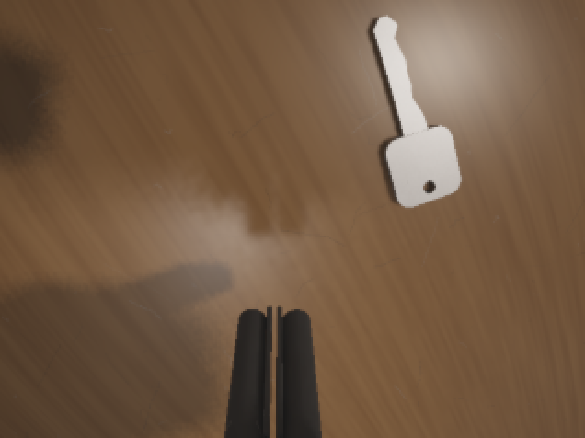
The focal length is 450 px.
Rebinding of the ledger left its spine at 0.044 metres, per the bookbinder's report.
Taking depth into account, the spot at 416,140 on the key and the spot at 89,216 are 0.098 metres apart.
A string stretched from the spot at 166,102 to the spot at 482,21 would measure 0.094 metres.
